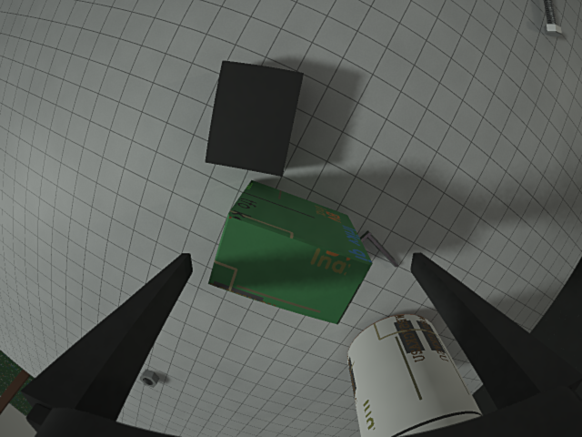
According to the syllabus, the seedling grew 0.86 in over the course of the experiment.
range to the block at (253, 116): 5 in
